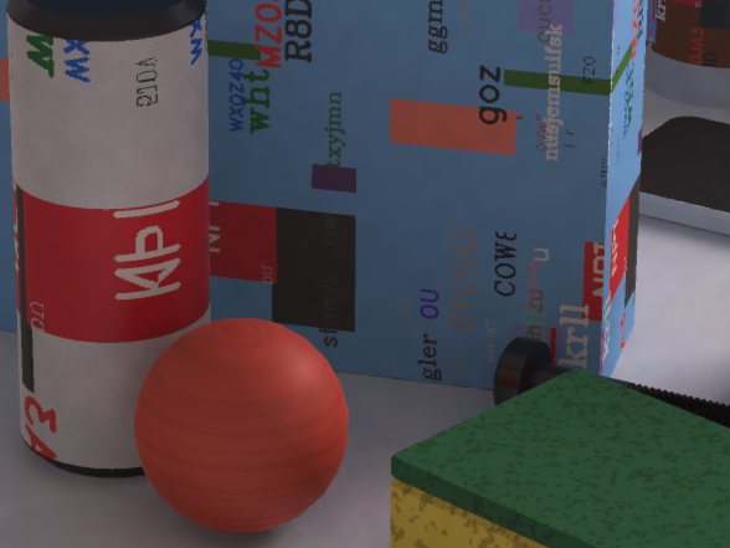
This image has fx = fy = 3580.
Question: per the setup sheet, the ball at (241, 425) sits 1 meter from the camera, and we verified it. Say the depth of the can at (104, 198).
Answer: Approx. 1.024 meters.

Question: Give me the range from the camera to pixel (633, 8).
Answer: Approx. 1.096 meters.

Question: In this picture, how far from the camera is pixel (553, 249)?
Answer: Approx. 1.097 meters.

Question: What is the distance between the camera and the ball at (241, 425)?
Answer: 1 meter.

